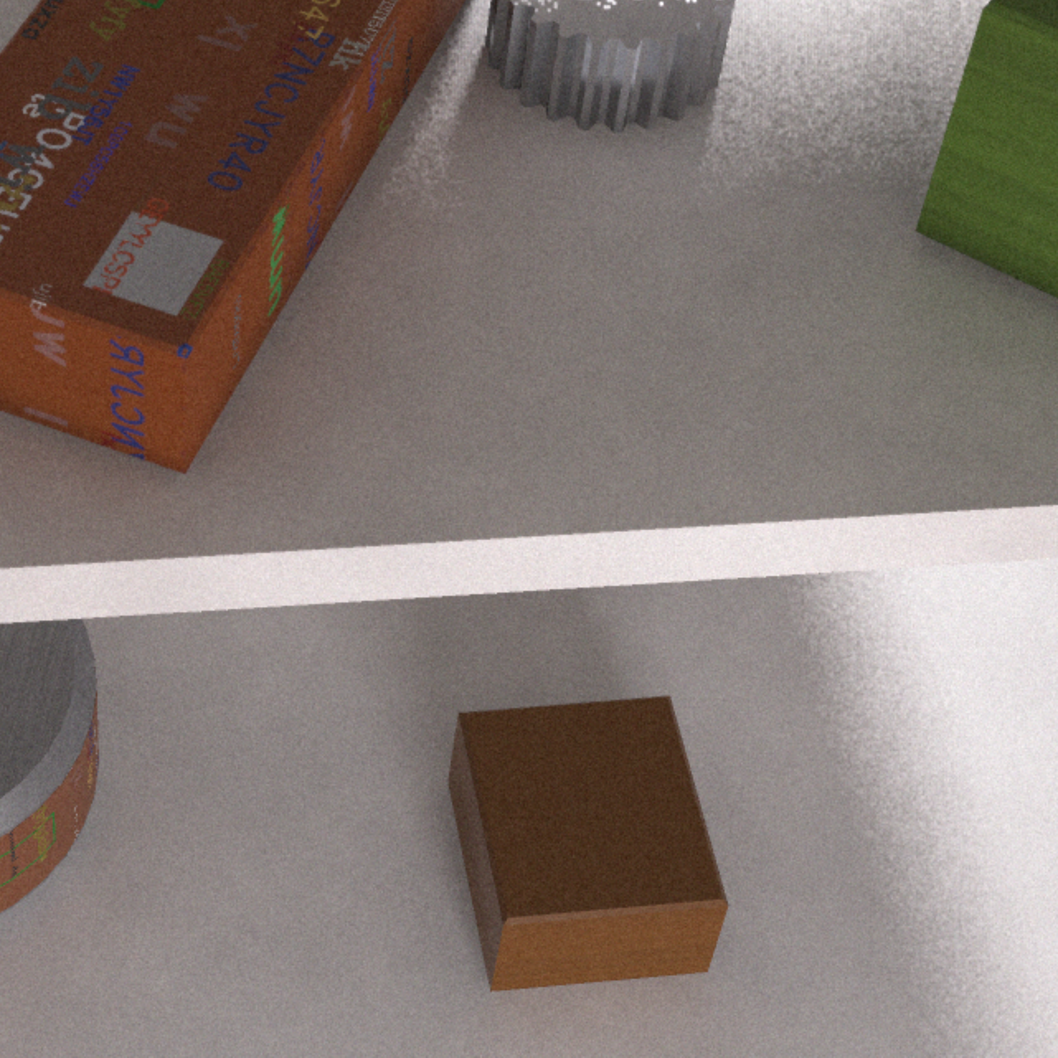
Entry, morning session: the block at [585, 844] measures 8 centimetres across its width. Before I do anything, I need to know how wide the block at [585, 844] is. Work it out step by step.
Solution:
Real size: about 8.0 cm (your figure)
So the width is 8.0 cm.
